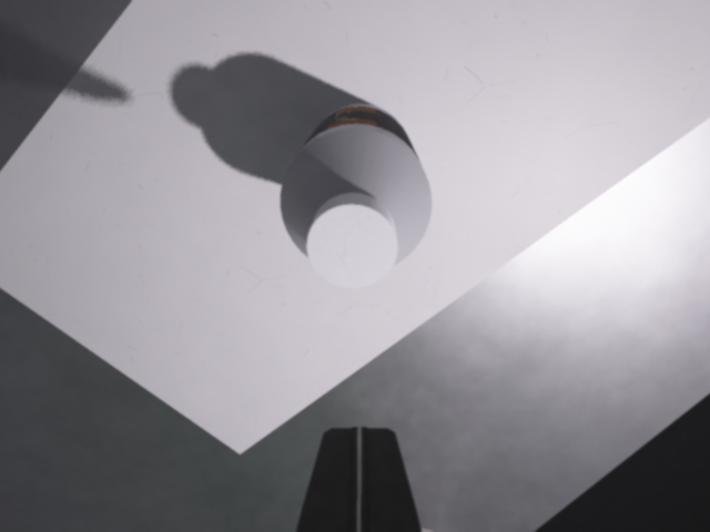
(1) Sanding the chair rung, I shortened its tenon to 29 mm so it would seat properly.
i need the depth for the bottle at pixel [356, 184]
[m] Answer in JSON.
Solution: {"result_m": 0.155}
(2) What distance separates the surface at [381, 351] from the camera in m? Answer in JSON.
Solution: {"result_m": 0.334}
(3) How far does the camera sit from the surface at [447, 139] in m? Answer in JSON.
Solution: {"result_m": 0.264}
